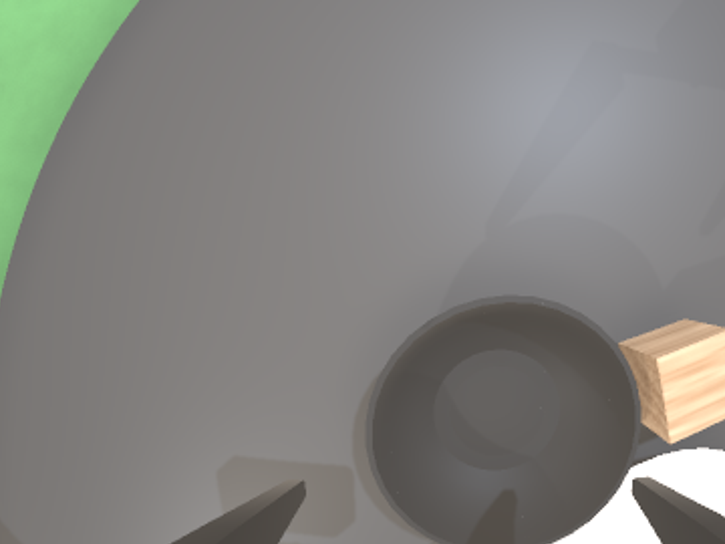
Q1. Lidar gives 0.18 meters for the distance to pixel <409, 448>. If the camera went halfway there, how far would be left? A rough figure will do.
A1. 0.09 meters

